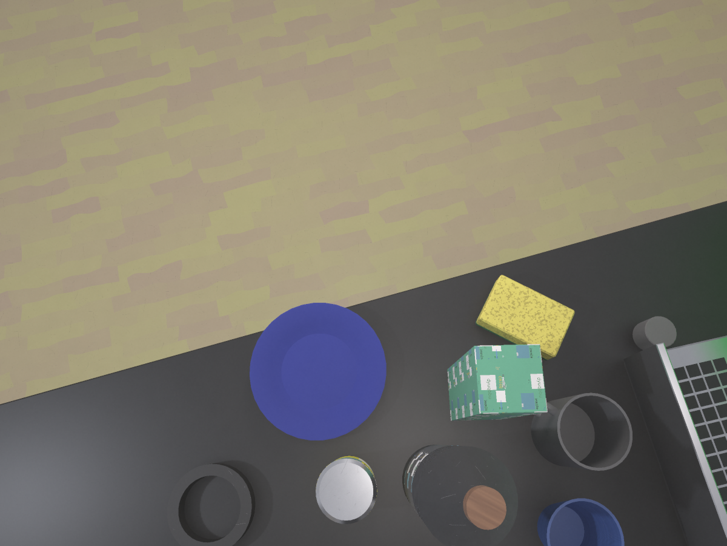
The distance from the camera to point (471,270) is 1758mm.
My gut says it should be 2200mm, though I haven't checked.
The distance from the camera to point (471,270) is 1758mm.
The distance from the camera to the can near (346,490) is 609mm.
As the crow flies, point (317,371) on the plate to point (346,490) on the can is 188mm.
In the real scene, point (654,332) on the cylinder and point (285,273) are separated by 1193mm, point to point.
